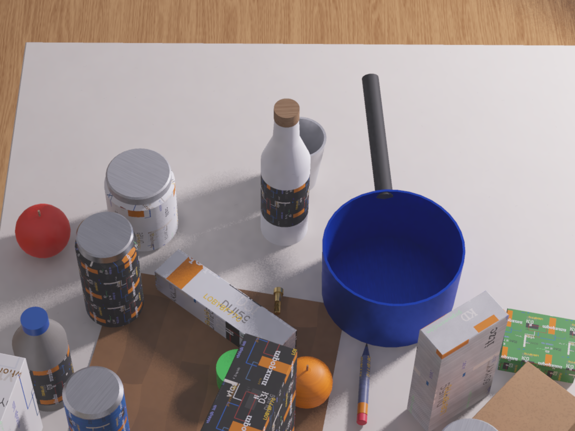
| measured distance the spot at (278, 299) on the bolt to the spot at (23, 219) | 0.3m. |
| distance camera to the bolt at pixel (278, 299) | 1.8m. |
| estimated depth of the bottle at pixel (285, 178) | 1.7m. |
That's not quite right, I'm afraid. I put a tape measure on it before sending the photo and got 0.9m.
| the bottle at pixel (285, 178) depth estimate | 0.9m. |
